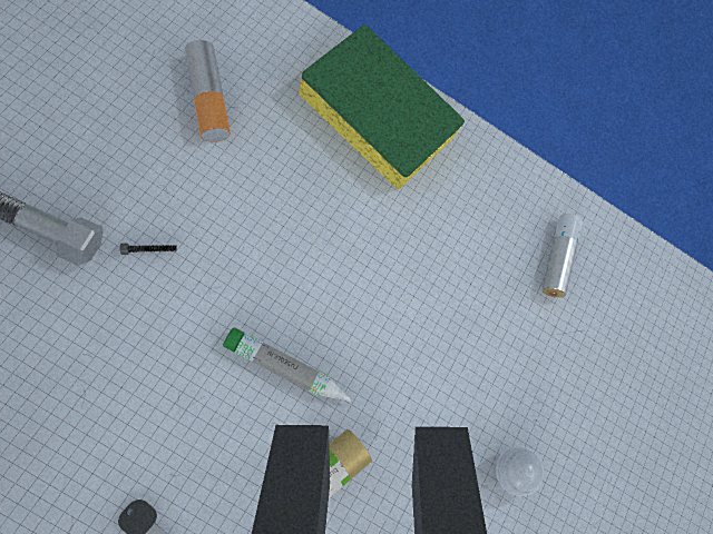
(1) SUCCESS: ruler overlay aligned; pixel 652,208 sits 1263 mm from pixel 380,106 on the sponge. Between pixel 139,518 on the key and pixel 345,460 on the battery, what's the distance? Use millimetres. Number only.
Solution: 141
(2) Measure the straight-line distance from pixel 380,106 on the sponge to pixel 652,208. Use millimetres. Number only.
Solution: 1263
